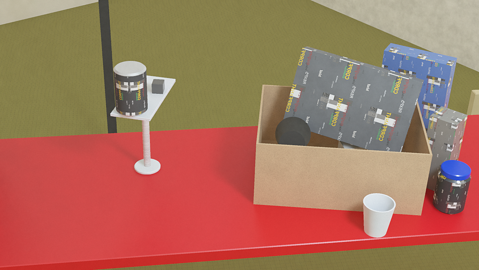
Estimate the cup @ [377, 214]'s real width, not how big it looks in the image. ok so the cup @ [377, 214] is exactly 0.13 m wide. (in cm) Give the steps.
Actual size = 13.0 cm (from the question)
Answer: 13.0 cm
